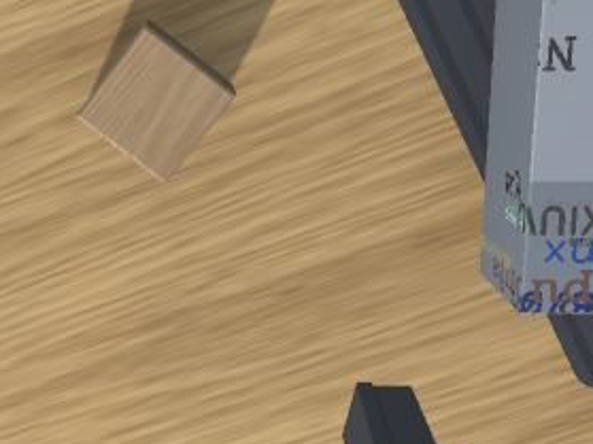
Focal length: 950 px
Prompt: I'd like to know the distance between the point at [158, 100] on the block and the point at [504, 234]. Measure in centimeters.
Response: approx. 16 cm

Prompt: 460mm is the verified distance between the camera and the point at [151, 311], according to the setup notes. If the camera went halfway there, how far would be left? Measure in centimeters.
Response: 23 cm

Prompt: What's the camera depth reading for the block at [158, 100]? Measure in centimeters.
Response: approx. 38.8 cm

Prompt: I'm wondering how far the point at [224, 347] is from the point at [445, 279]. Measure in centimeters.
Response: approx. 10.8 cm

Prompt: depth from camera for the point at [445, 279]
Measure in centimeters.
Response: approx. 47.2 cm

